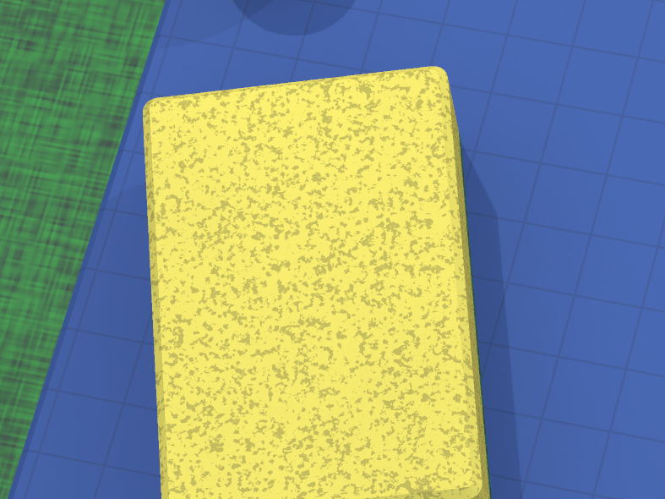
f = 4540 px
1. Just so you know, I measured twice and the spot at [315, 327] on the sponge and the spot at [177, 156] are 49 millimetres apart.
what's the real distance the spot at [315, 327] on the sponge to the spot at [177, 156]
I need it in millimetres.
49
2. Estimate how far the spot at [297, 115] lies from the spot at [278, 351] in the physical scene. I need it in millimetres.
53
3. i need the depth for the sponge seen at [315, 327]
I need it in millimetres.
898
